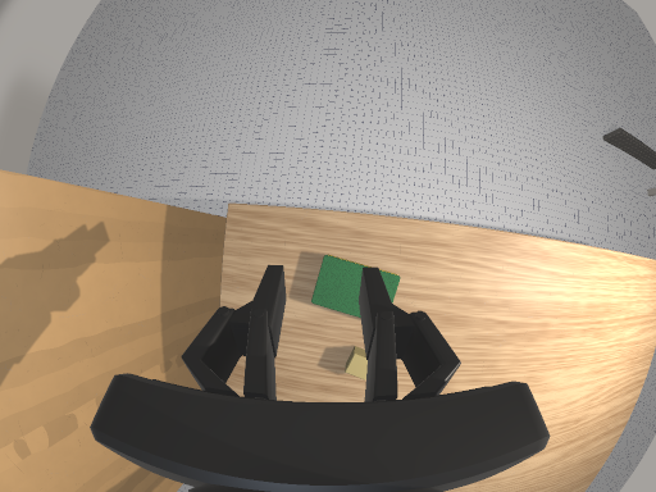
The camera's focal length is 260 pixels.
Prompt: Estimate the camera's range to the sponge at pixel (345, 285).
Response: 0.341 m.

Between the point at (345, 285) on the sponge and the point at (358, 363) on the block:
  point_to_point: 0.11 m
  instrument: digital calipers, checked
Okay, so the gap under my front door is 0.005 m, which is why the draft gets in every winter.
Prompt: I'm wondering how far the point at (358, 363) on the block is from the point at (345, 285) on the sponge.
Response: 0.11 m.

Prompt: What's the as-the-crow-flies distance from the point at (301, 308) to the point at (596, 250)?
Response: 0.548 m.

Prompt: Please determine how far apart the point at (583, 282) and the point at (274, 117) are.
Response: 1.485 m.

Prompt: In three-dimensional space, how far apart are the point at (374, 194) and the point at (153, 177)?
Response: 1.401 m.

